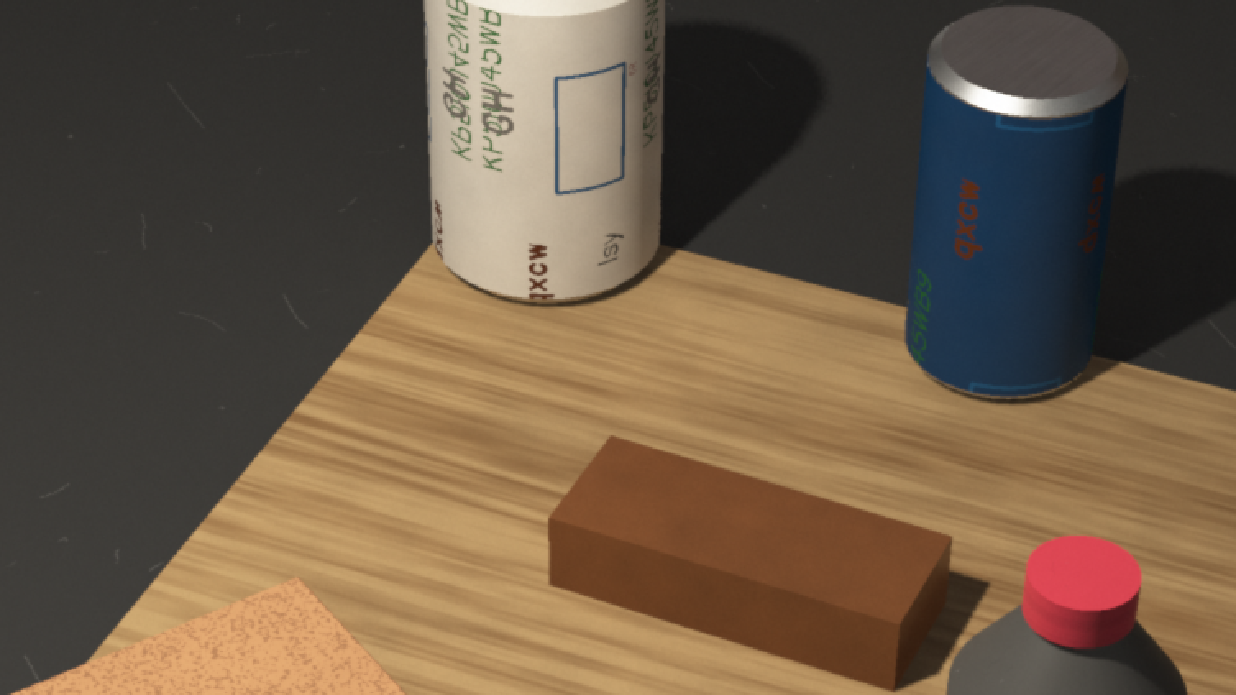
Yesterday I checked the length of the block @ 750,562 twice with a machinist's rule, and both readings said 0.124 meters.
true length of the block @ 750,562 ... 0.124 meters
